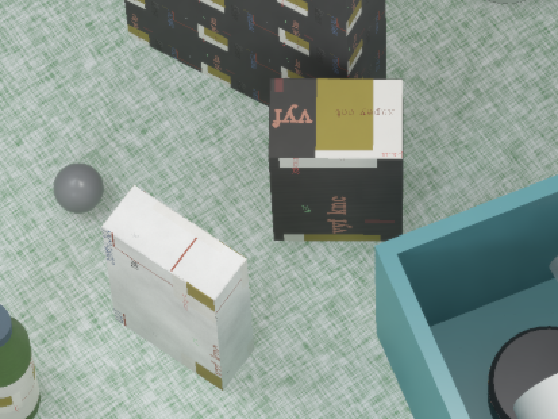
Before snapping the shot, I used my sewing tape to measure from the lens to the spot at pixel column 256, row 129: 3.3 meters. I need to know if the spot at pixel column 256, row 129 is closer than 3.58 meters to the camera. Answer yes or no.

yes

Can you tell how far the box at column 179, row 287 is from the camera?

~3.11 meters

